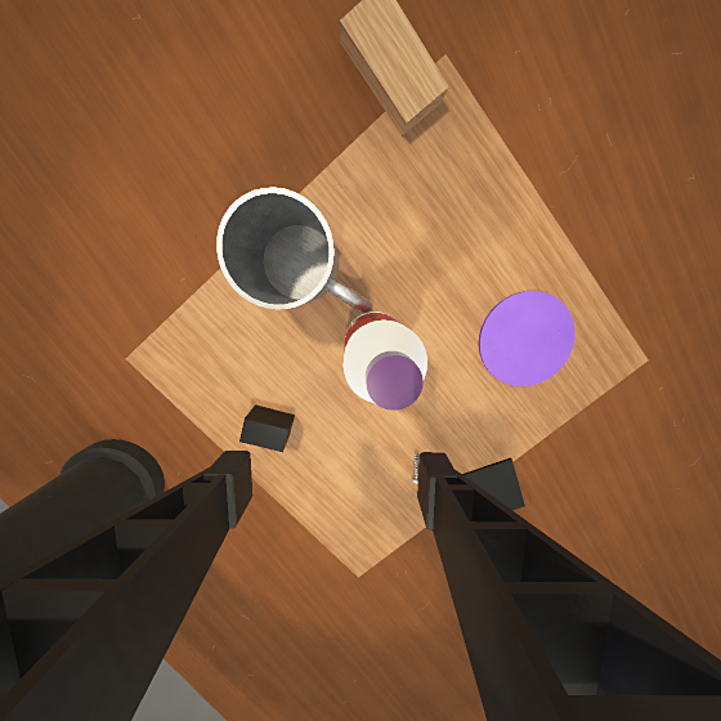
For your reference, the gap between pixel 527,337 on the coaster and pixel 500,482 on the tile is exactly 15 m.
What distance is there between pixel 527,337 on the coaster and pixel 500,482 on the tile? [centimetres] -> About 15 cm, going by the photo. Is 15 m a typo?
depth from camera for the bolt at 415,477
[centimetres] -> 34 cm
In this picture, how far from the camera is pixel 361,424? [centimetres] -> 33 cm
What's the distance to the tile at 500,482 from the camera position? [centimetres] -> 35 cm
